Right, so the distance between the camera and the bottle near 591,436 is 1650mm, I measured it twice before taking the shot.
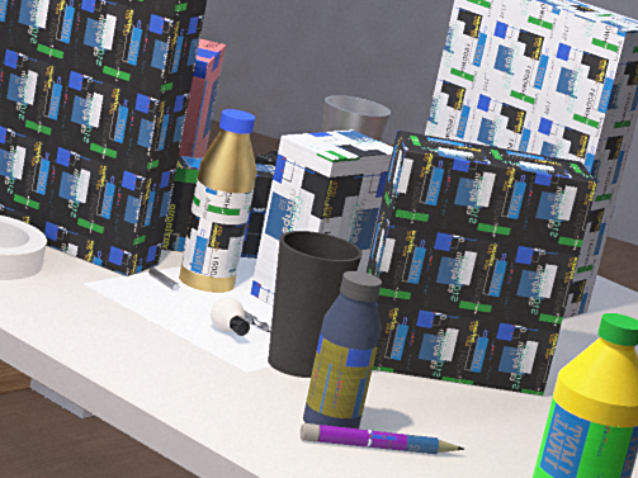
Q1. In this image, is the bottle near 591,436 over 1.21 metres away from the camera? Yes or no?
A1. yes

